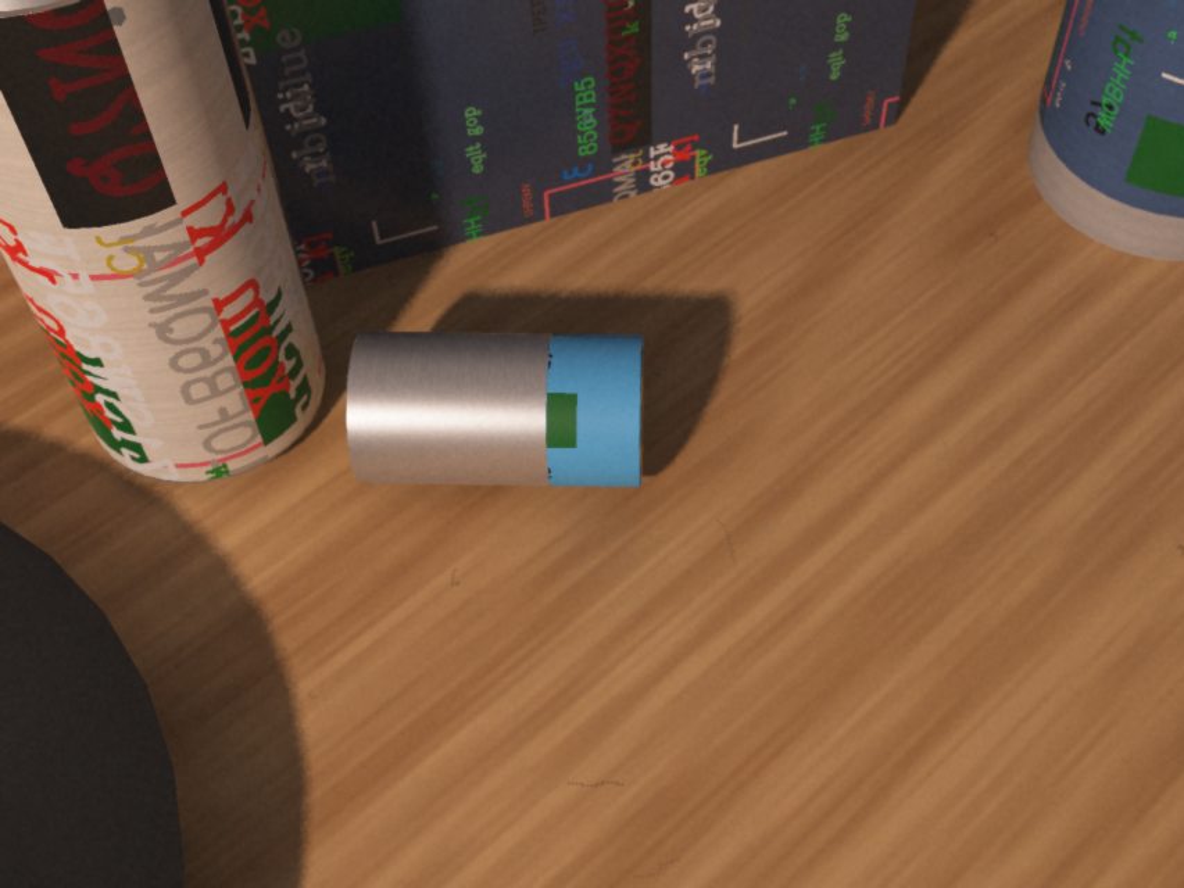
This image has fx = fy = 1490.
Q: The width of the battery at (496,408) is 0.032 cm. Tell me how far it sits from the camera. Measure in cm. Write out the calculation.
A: 0.032 cm can't be right, so I'll go by the picture.
True span: about 3.2 cm
Opposite edges: (493, 485), (496, 333)
Span in pixels = sqrt((496 - 493)^2 + (485 - 333)^2) = 152 px
Depth = focal length * true span / span in pixels = 1490 * 3.2 / 152 = 31.4 cm
